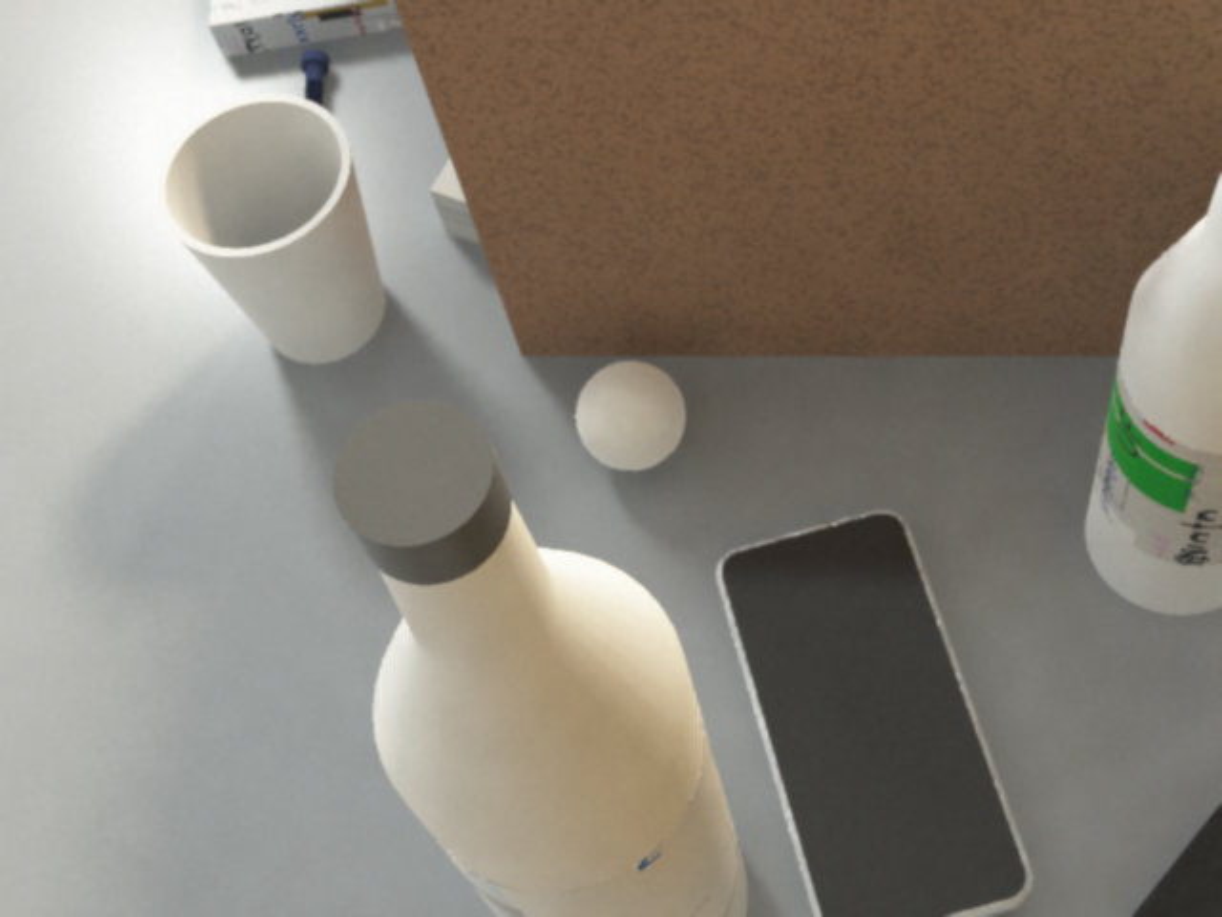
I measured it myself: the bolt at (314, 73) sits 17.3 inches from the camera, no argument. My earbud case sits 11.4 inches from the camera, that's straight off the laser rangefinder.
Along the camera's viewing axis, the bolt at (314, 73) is 17.3 inches out.
